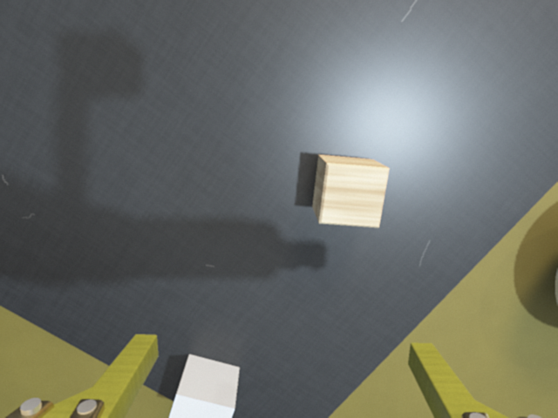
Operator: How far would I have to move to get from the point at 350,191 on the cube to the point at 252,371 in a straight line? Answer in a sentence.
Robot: The distance is about 0.138 m.
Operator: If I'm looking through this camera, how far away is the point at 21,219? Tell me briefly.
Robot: Close to 0.199 m.
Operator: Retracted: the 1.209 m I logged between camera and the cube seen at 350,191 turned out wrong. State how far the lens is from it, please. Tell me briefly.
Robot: Close to 0.169 m.
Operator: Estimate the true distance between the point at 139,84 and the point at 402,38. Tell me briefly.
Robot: roughly 0.132 m
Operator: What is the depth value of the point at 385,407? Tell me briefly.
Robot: Depth: 0.243 m.
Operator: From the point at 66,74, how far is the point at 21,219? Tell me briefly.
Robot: Approximately 0.084 m.
